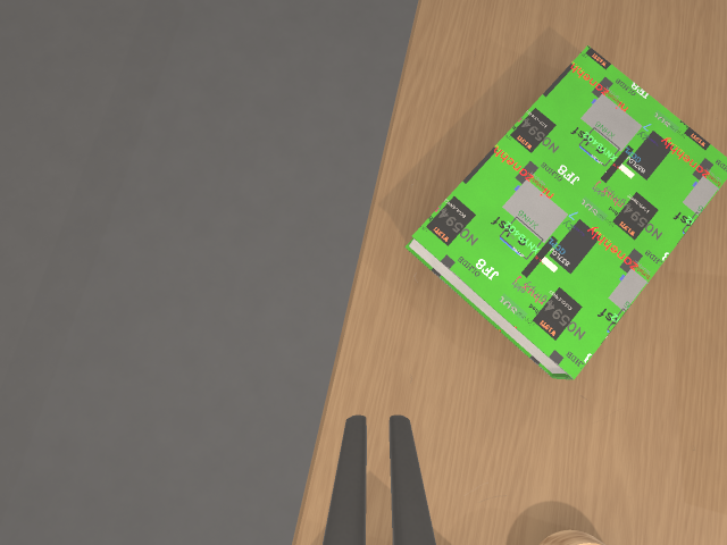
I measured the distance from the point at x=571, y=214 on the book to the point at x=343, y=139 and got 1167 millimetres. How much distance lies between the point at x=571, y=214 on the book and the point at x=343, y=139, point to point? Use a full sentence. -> From the point at x=571, y=214 on the book to the point at x=343, y=139 it is 1167 millimetres.
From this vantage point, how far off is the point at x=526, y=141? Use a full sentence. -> The range from the camera to the point at x=526, y=141 is 368 millimetres.
